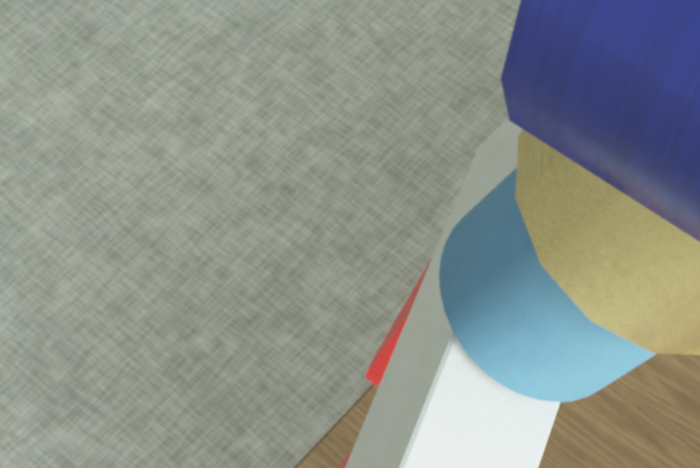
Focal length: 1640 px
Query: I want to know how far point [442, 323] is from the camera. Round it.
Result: 0.41 metres
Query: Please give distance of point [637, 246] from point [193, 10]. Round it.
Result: 1.76 metres
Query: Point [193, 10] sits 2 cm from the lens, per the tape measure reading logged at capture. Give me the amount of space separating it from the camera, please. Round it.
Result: Roughly 2.04 metres. The 2 cm figure must have the wrong number or unit.
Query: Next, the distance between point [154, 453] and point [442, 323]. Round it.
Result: 1.39 metres
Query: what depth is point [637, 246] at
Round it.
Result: 0.32 metres
